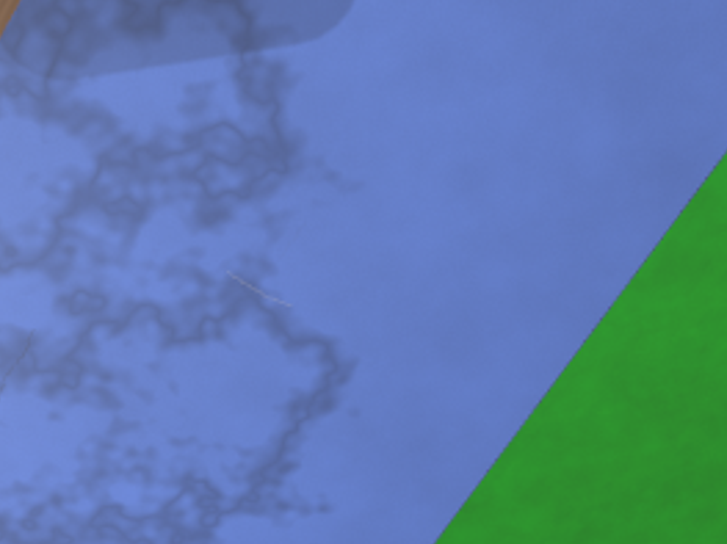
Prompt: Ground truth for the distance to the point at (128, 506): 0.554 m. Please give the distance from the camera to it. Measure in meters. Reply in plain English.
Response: Along the camera's viewing axis, the point at (128, 506) is 0.554 m out.

